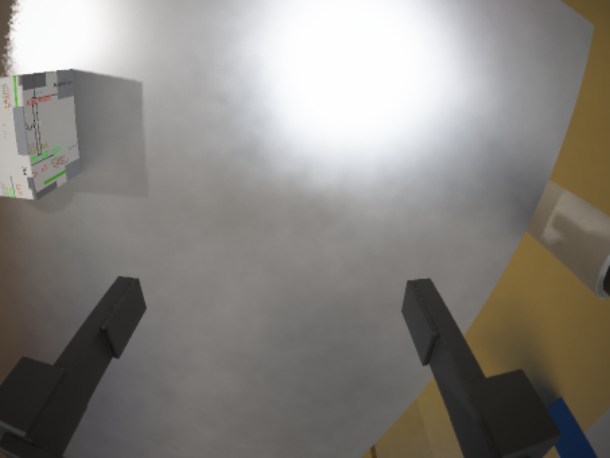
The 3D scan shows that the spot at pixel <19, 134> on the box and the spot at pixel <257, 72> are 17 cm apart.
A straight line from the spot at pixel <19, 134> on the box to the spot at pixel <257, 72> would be 17 cm long.
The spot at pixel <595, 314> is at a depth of 168 cm.
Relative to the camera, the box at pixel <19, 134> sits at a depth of 16 cm.
